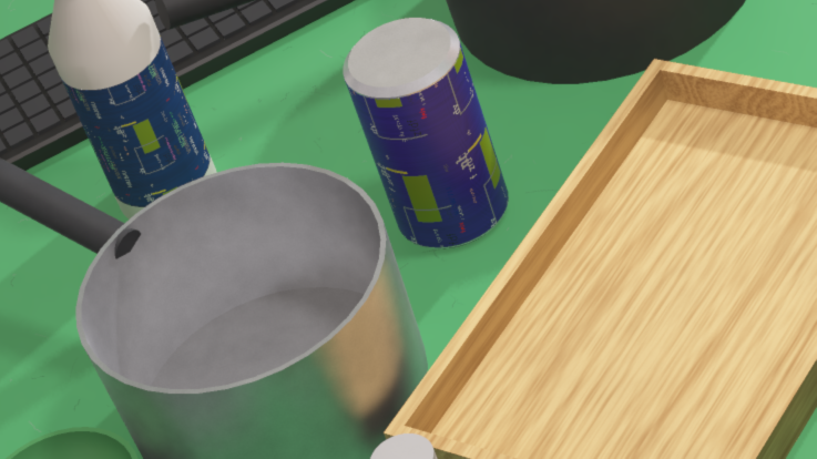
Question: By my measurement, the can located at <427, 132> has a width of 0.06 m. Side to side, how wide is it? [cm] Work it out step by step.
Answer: True size = 6.0 cm (as stated)
No estimate is needed, so the answer is 6.0 cm.
